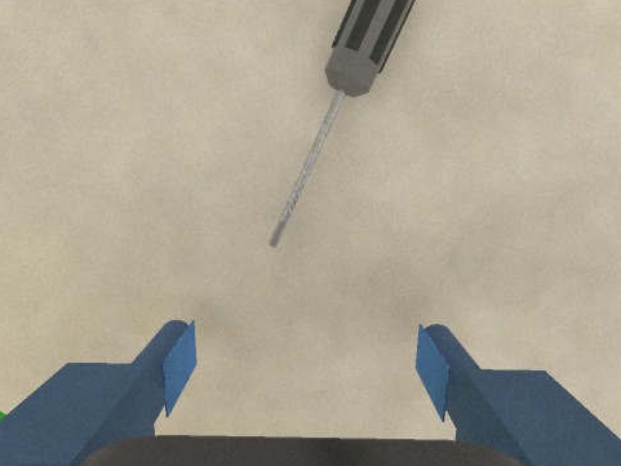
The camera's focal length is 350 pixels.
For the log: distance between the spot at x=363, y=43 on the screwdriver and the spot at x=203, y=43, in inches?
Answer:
2.2 in
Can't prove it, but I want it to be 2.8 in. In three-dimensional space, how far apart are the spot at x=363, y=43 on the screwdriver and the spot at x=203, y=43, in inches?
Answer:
2.2 in
